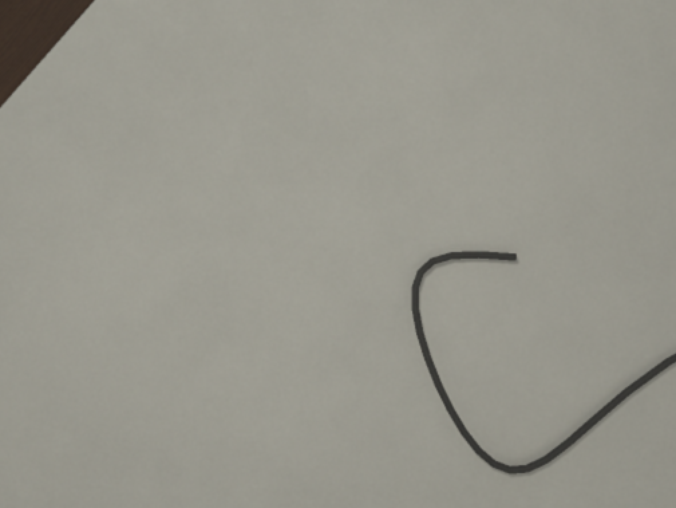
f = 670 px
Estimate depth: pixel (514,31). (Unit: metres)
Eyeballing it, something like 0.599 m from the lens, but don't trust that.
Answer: 0.413 m.
